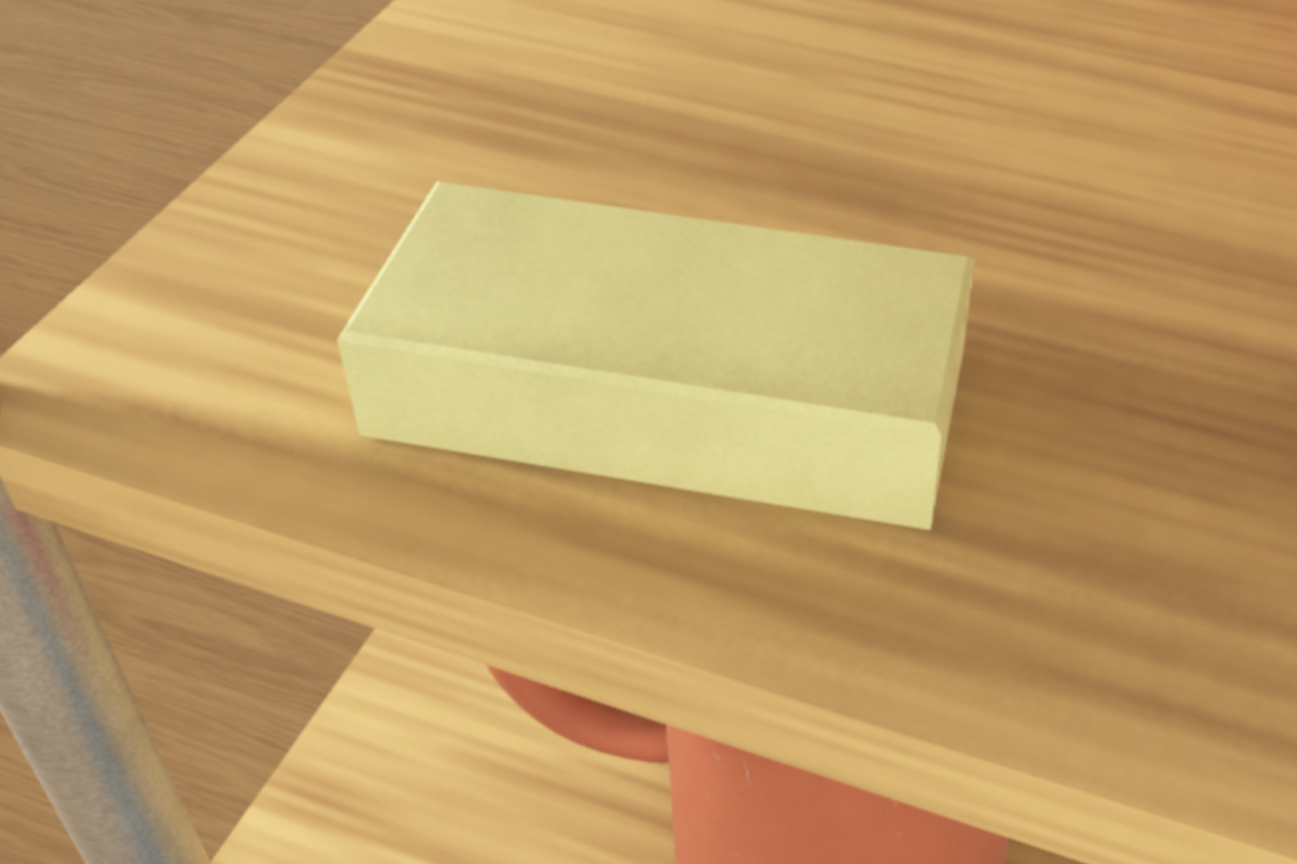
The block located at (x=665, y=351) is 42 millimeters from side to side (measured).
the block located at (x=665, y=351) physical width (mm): 42
